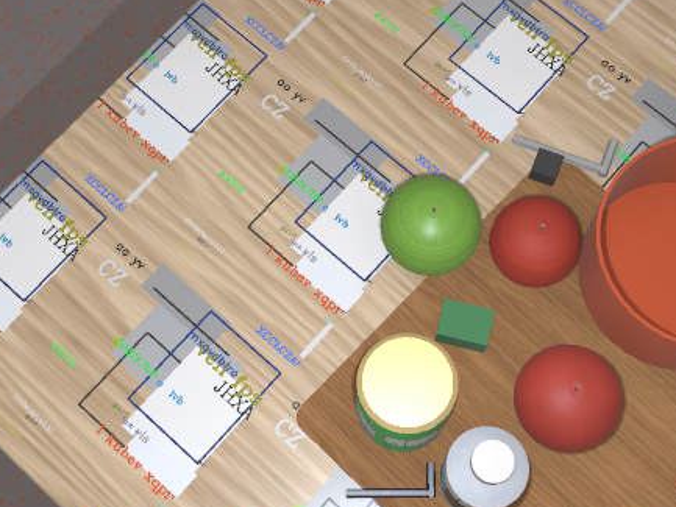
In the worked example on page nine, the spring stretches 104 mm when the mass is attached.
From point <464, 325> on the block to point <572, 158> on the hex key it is 182 mm.
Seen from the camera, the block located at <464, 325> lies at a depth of 985 mm.
